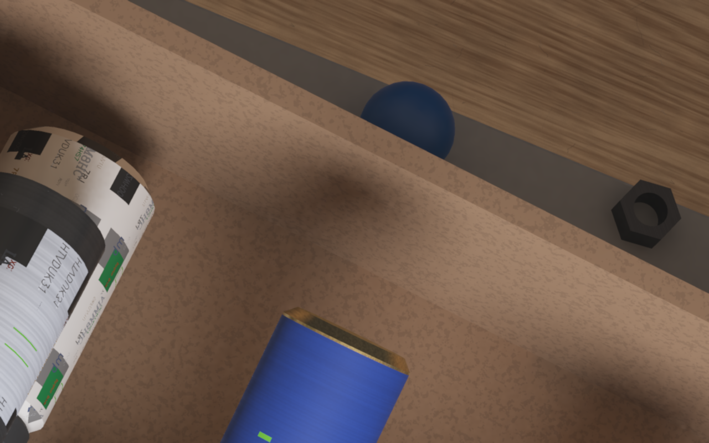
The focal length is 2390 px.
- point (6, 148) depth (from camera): 99 cm
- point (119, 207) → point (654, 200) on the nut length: 26 cm
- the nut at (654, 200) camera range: 109 cm
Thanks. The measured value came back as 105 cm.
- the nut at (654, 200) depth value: 105 cm
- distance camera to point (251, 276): 100 cm
